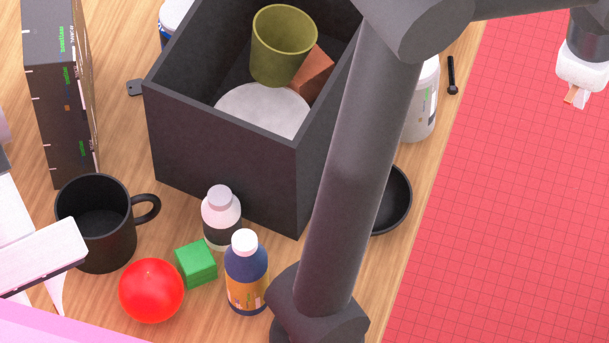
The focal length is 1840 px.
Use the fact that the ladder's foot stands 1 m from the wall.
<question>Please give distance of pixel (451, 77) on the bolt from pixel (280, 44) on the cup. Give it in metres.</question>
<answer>0.23 m.</answer>
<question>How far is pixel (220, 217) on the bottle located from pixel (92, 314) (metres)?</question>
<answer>0.2 m.</answer>
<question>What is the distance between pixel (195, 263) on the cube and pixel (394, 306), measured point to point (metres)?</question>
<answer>0.83 m.</answer>
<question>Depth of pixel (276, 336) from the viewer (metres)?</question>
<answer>2.17 m.</answer>
